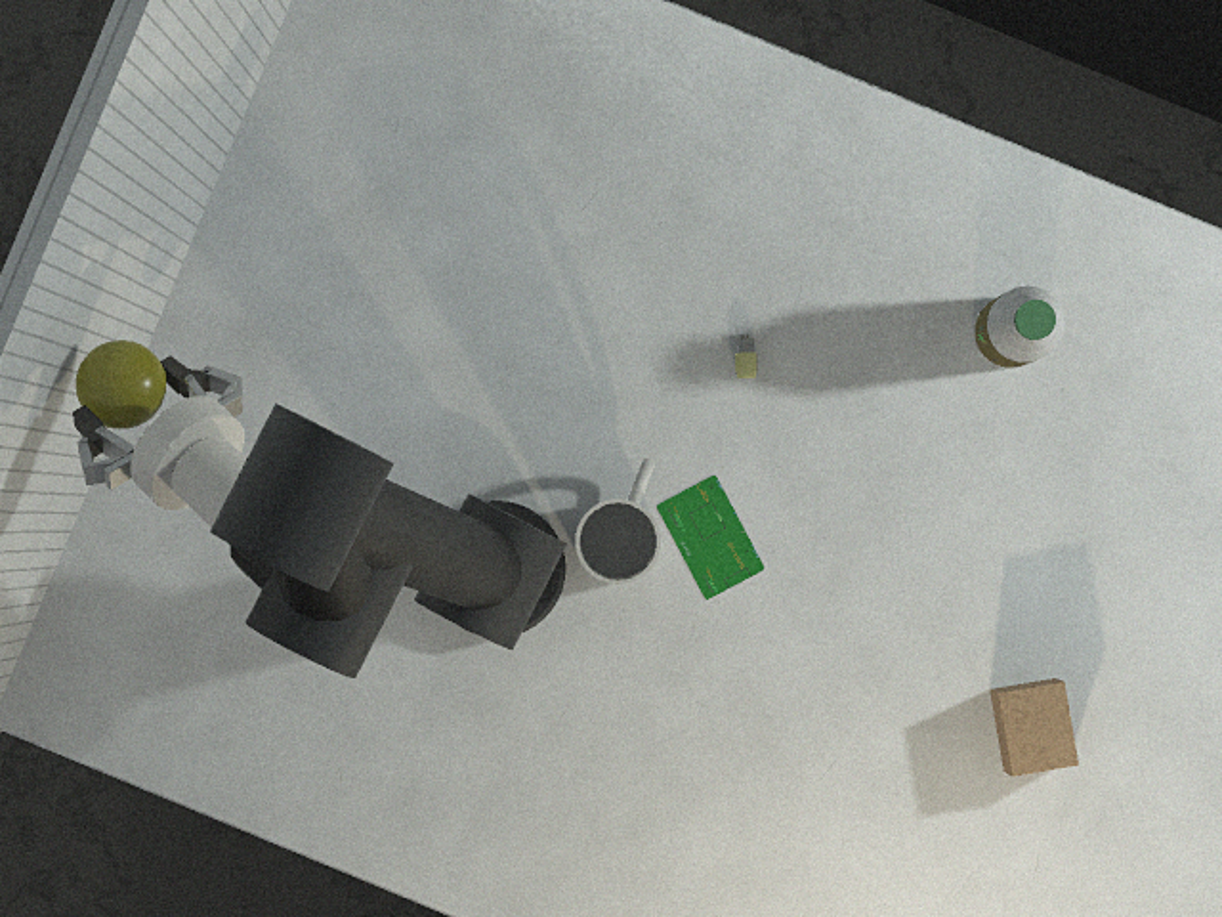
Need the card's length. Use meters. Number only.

0.08

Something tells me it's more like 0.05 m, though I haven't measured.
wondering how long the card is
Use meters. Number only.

0.08

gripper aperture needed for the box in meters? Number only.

0.06

